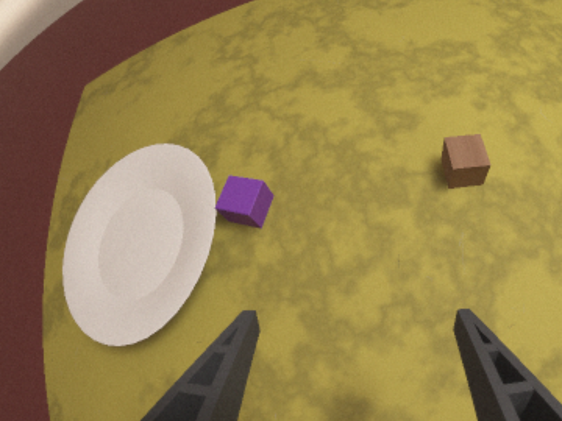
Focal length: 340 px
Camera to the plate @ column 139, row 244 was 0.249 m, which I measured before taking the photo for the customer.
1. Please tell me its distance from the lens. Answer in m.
0.249 m
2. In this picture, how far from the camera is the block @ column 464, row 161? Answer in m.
0.173 m
